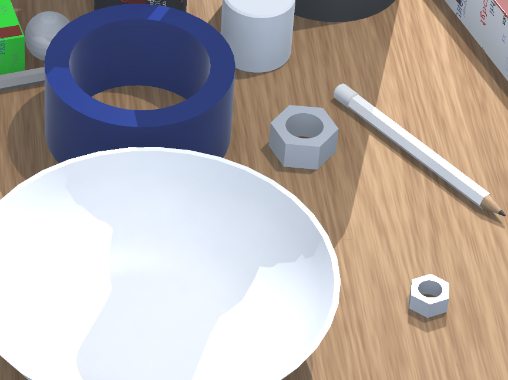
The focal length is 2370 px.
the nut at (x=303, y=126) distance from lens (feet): 4
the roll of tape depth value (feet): 4
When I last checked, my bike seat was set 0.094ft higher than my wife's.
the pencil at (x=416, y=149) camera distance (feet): 4
